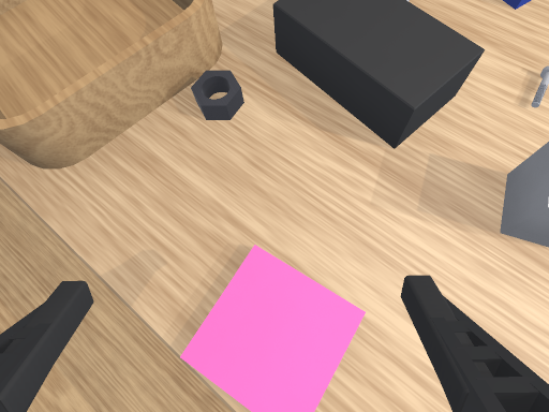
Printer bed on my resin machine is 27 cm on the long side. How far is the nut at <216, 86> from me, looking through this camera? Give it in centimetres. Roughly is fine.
It's roughly 26 cm from the lens.
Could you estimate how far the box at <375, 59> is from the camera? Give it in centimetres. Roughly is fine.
Looks like 21 cm.
